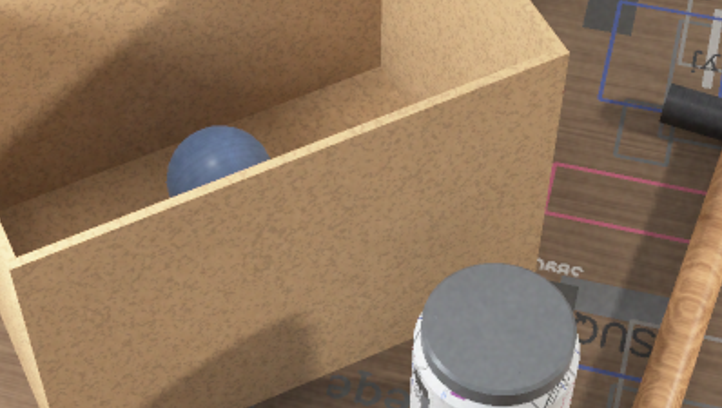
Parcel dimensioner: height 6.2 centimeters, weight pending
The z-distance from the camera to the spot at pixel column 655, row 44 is 116.2 centimeters.
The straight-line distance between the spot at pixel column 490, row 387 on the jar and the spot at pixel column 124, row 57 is 31.8 centimeters.
